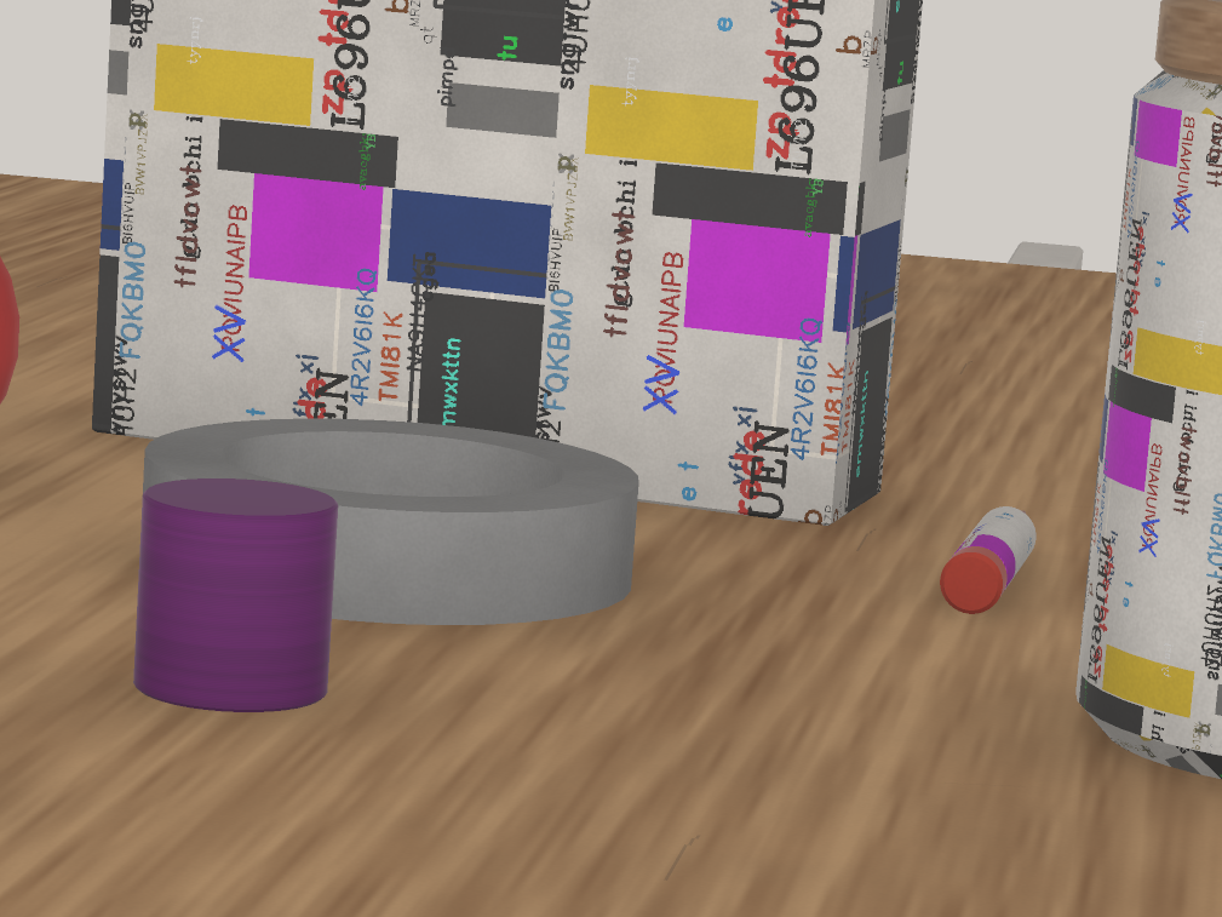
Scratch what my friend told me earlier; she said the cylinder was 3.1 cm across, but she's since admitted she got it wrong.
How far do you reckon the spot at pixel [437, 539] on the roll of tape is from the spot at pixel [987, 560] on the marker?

12.8 cm

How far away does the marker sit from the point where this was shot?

88.1 cm

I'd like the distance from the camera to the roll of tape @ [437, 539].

83.5 cm

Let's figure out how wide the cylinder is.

3.6 cm

